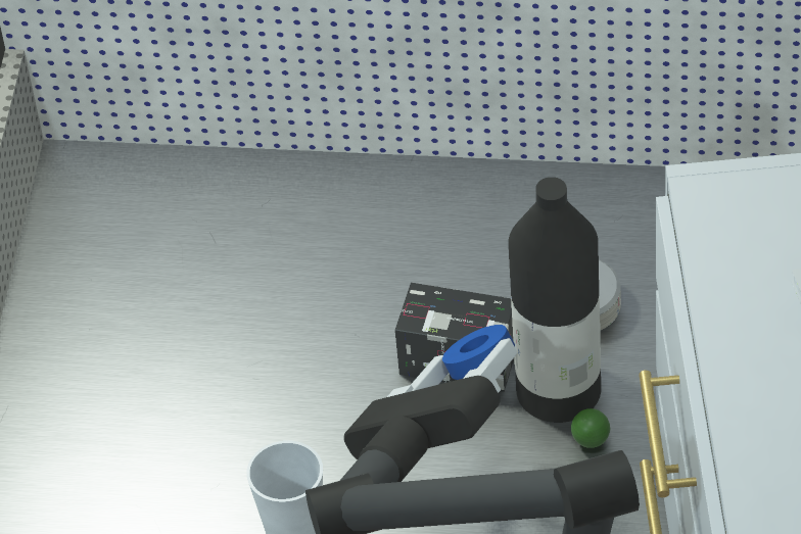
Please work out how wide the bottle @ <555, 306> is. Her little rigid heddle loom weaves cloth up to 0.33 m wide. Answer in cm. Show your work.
Distance from the camera ≈ 321.5 cm
Opposite edges: (511, 300), (599, 298)
Span in the image = √((599 − 511)² + (300 − 298)²) = 88 px
Focal length ≈ 3260 px
Actual span = distance from the camera × span in the image ÷ focal length = 321.5 × 88 ÷ 3260 = 8.7 cm
